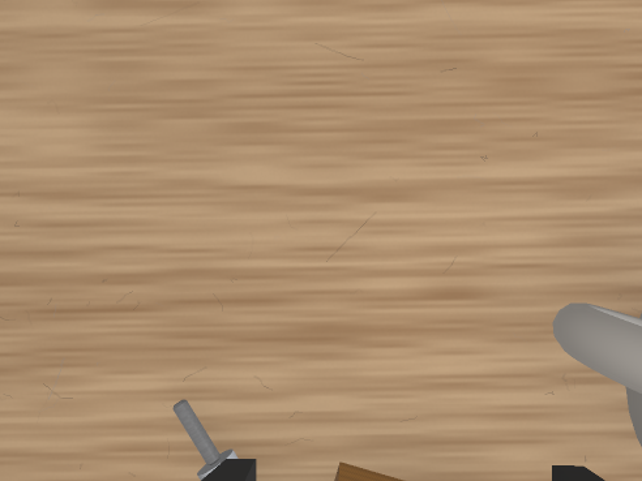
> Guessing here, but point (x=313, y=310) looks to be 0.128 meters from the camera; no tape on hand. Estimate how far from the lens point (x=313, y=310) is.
~0.161 meters
